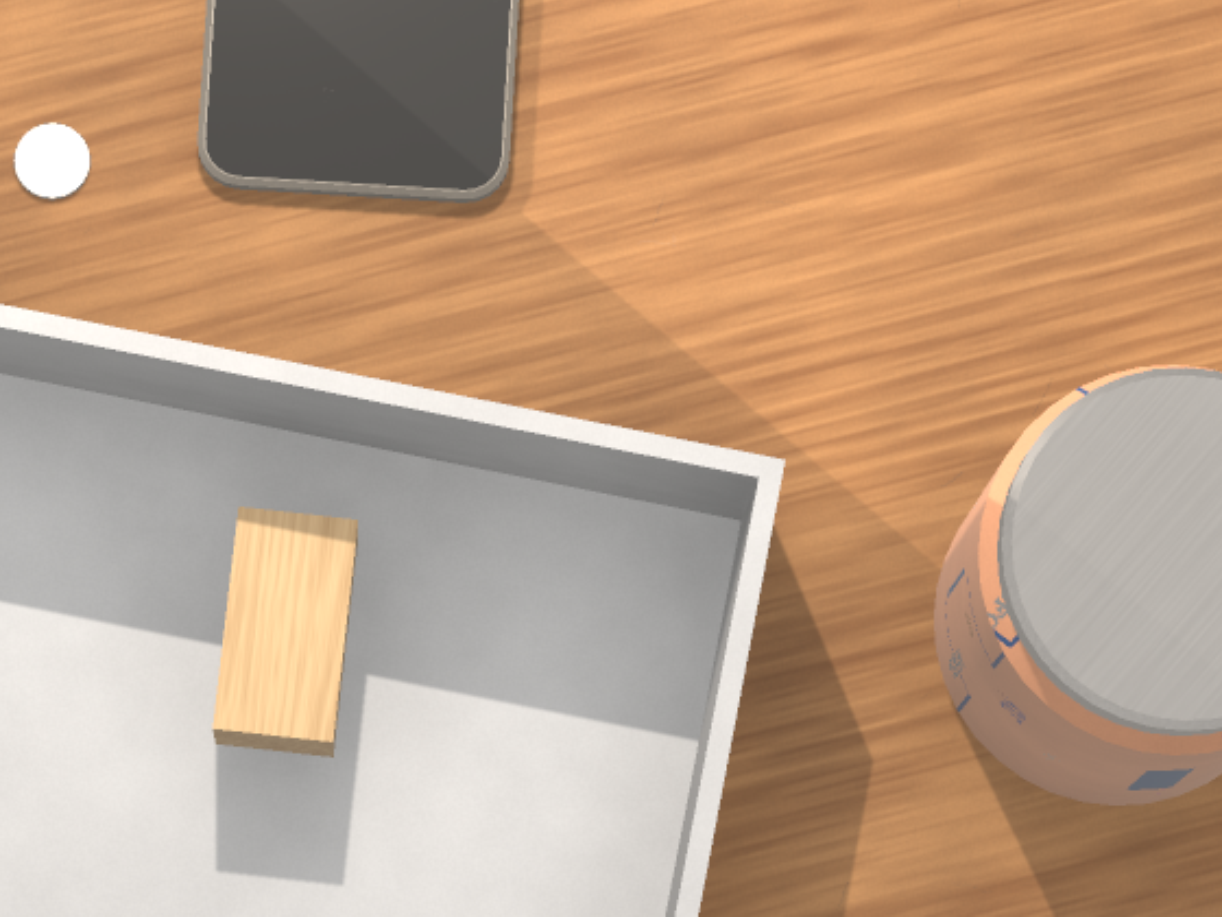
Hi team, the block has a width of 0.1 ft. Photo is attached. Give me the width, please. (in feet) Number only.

0.1

